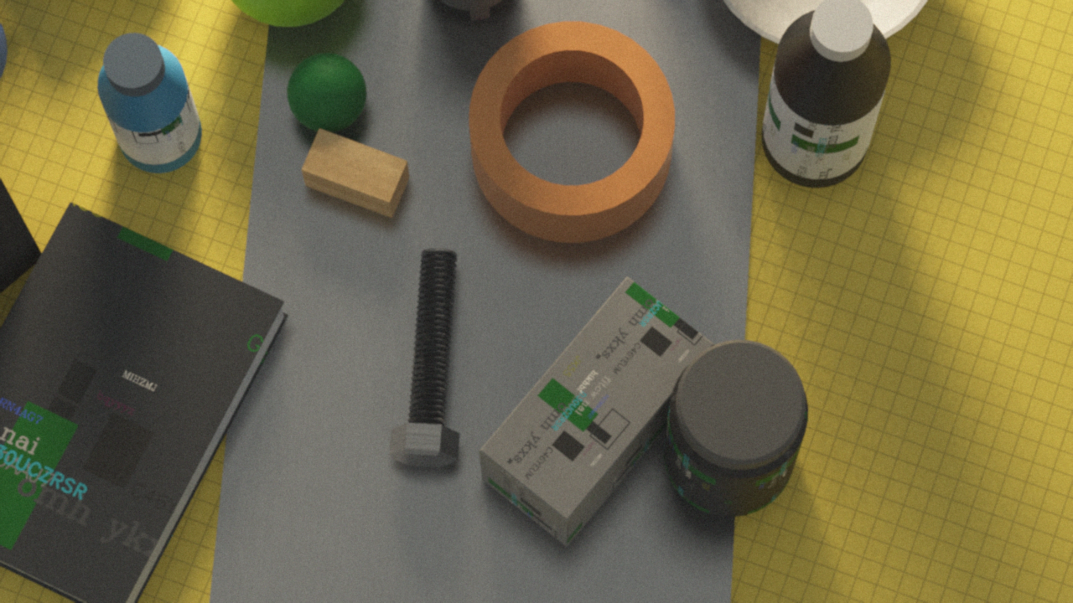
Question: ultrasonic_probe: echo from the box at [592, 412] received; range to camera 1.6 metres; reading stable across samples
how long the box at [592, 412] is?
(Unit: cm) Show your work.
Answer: Depth ≈ 160.0 cm (given)
Opposite edges: (516, 506), (676, 314)
Size in pixels = √((676 − 516)² + (506 − 314)²) = 250 px
Focal length ≈ 3060 px
True size = depth × size in pixels ÷ focal length = 160.0 × 250 ÷ 3060 = 13.1 cm
